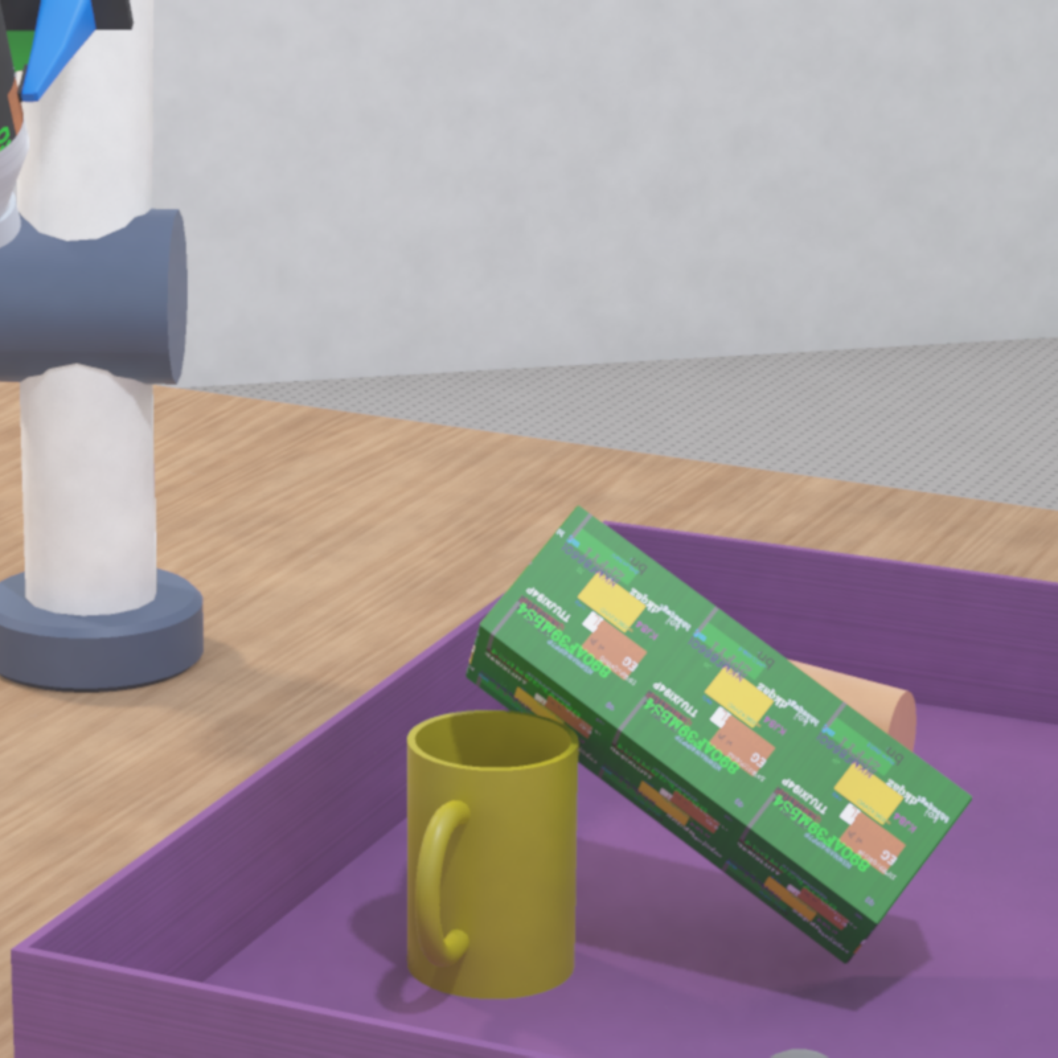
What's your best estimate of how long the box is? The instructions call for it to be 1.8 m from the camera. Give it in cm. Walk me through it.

Distance ≈ 148.7 cm
Edge pixels: (513, 584), (910, 881)
Span in pixels = √((910 - 513)² + (881 - 584)²) = 496 px
Focal length ≈ 3660 px
True span = distance · span in pixels / focal length = 148.7 · 496 / 3660 = 20.2 cm
